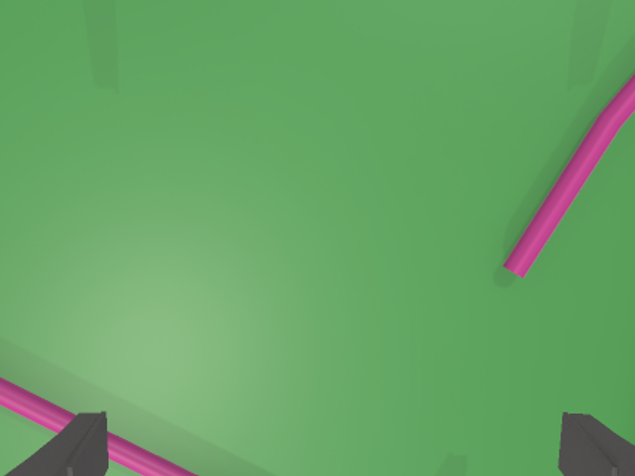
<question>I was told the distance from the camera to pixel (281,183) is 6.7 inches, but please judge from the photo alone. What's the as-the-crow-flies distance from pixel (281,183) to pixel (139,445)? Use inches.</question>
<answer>3.1</answer>
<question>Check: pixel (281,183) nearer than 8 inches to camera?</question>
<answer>Yes.</answer>
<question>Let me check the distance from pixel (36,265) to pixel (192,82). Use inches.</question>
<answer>2.4</answer>
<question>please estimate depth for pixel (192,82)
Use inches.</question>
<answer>5.9</answer>
